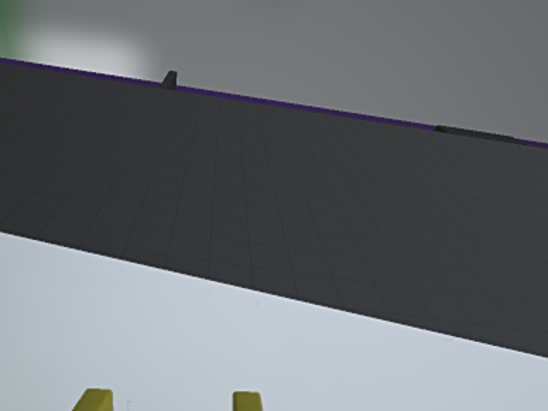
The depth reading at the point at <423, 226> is 12.4 inches.
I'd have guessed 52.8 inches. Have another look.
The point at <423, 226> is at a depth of 12.4 inches.
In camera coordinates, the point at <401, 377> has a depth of 6.8 inches.
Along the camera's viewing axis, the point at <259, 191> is 12.1 inches out.
